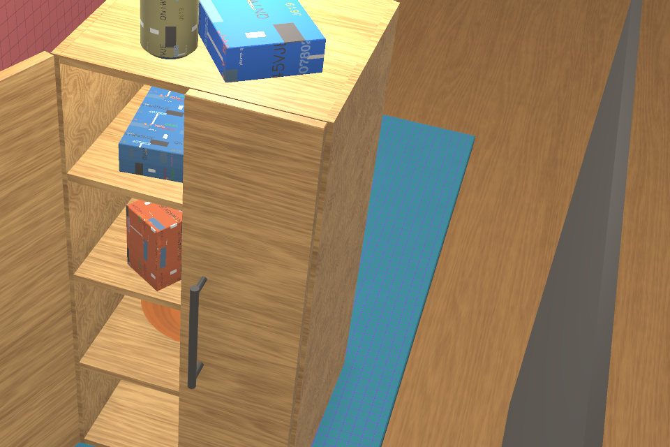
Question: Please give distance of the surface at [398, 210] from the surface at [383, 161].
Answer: 0.16m

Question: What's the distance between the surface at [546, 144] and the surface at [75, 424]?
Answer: 2.55m

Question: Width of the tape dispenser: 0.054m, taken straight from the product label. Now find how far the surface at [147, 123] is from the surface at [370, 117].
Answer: 0.28m

